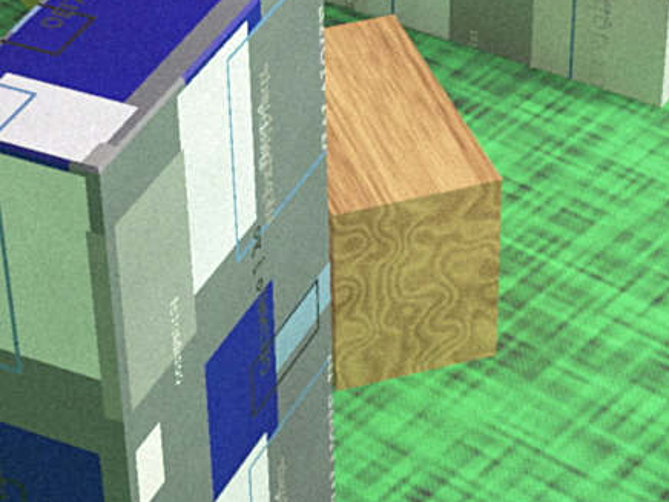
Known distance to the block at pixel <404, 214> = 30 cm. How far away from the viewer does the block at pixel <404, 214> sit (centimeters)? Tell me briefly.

The range from the camera to the block at pixel <404, 214> is 30 cm.

